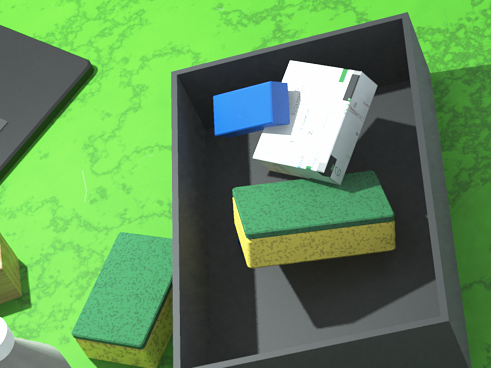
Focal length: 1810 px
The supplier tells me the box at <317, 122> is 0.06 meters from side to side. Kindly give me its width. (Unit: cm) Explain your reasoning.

True size = 6.0 cm (from the question)
So the width is 6.0 cm.
